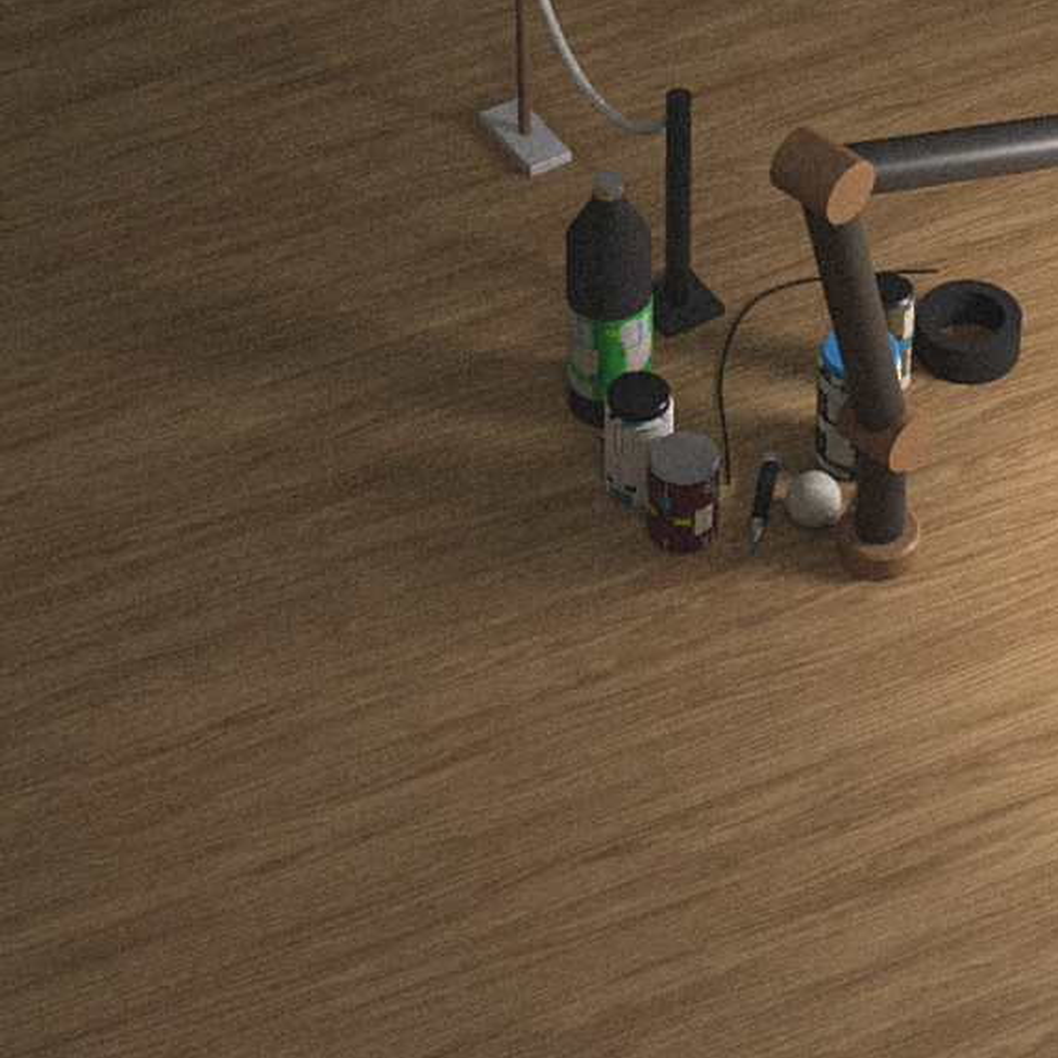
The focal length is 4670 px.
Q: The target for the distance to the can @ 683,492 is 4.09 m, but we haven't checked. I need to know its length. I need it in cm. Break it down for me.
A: Distance from the camera ≈ 474.1 cm
Endpoints: (683, 431), (683, 552)
Apparent span = 552 - 431 = 121 px
True span = distance from the camera · apparent span / focal length = 474.1 · 121 / 4670 = 12.3 cm
